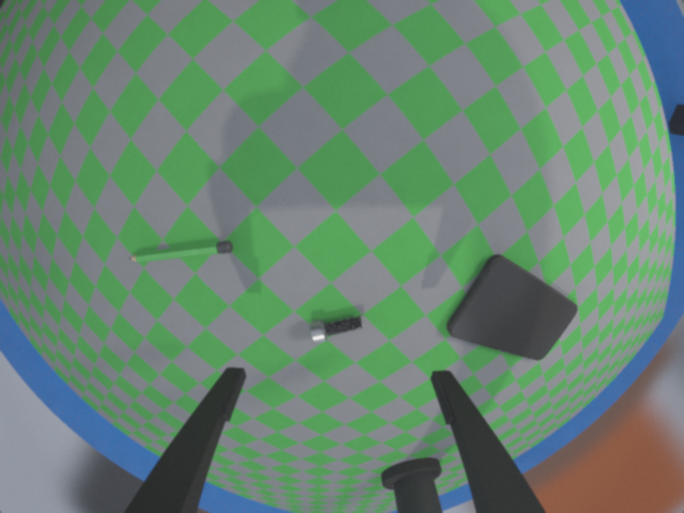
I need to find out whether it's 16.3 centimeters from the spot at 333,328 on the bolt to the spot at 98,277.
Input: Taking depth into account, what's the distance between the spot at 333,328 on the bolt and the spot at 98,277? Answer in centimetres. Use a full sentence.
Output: A string stretched from the spot at 333,328 on the bolt to the spot at 98,277 would measure 20.6 centimeters.
